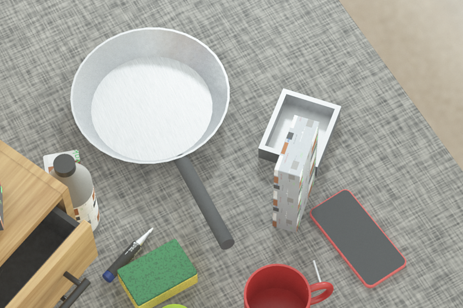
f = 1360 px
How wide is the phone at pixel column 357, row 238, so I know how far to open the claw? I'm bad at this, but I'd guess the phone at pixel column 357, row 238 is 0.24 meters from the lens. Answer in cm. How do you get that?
Distance from the camera: about 196.1 cm
Edges: (339, 253), (376, 223)
Size in pixels = sqrt((376 - 339)^2 + (253 - 223)^2) = 48 px
Actual size = distance from the camera * size in pixels / focal length = 196.1 * 48 / 1360 = 6.9 cm
